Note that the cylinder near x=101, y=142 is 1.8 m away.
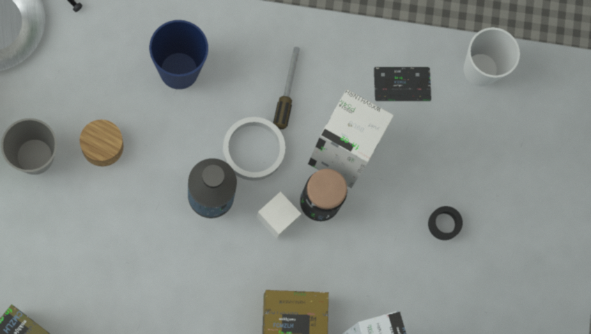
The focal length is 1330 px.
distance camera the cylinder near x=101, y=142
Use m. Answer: 1.8 m
